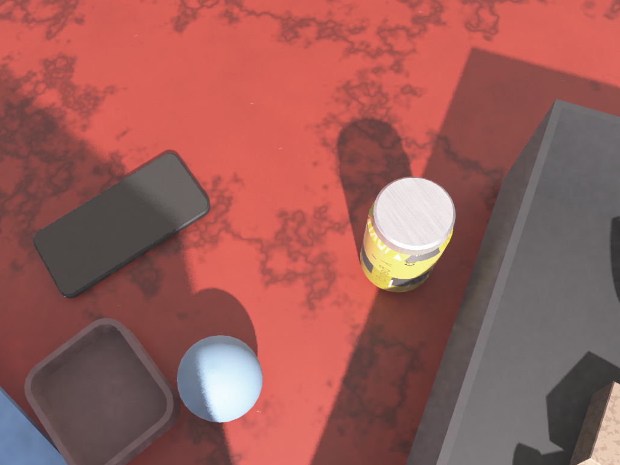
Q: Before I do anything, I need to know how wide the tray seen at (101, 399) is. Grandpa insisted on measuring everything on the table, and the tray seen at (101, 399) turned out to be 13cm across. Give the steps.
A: Real span ≈ 13.0 cm (from the question)
There's nothing to calculate: the width is 13.0 cm.
